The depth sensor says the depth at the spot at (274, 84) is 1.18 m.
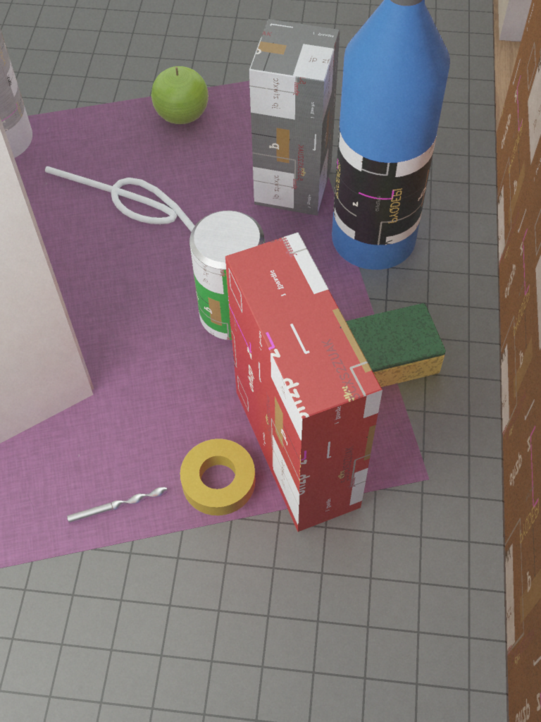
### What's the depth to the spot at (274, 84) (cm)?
118 cm

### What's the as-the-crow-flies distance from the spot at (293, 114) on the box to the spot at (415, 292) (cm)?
29.7 cm

